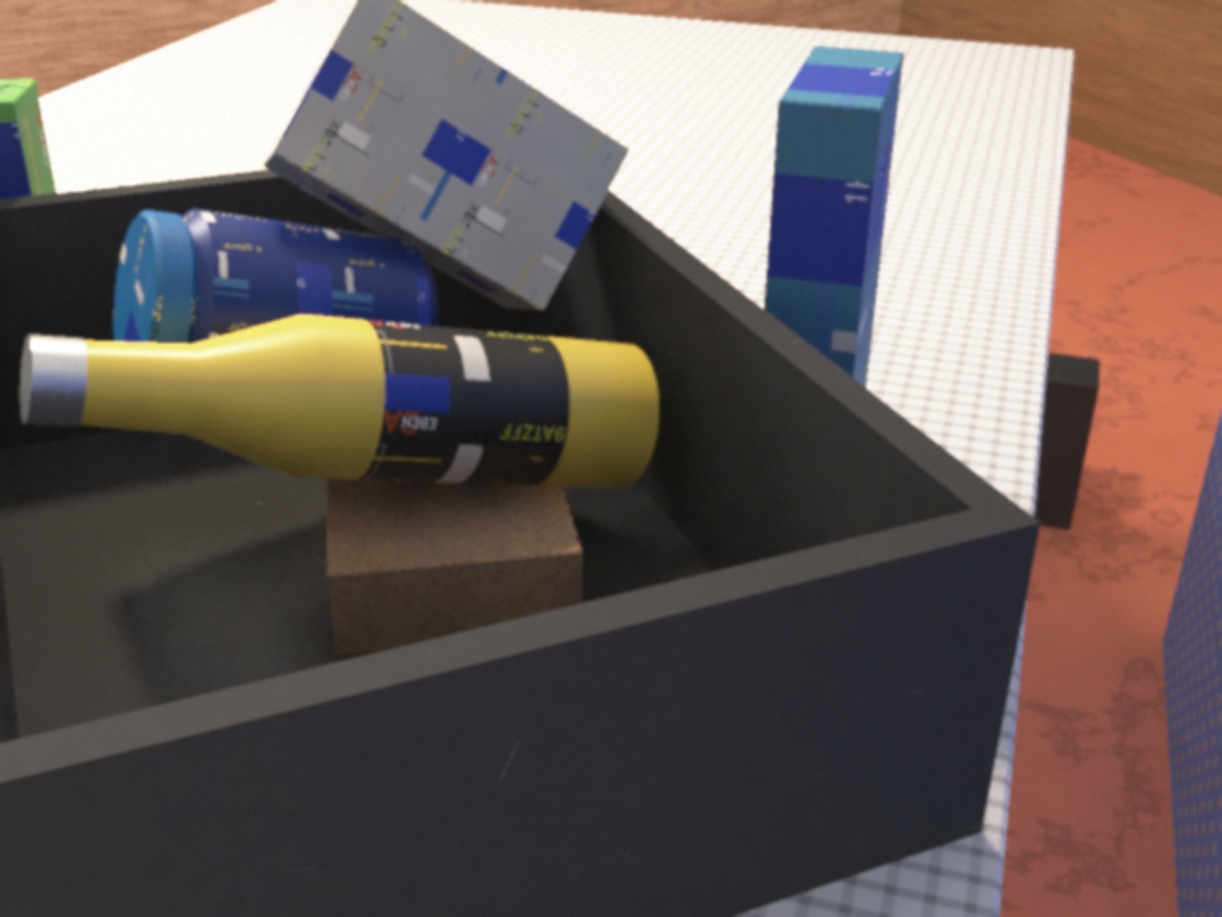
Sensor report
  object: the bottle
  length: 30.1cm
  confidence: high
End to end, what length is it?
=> 30.1cm
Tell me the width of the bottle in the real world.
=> roughly 7.4cm
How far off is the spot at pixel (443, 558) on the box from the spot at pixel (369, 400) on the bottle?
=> roughly 8.7cm
